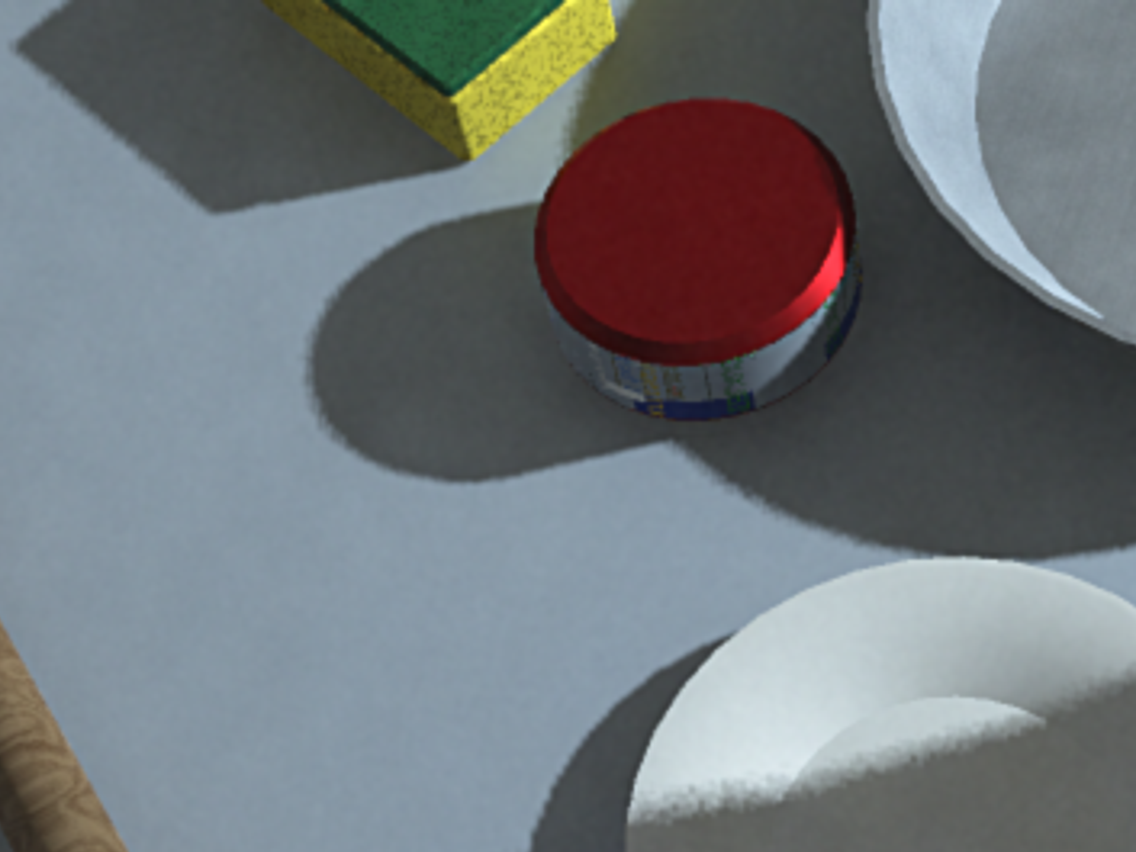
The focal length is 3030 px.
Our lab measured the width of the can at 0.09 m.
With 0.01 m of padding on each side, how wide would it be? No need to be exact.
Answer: 0.11 m
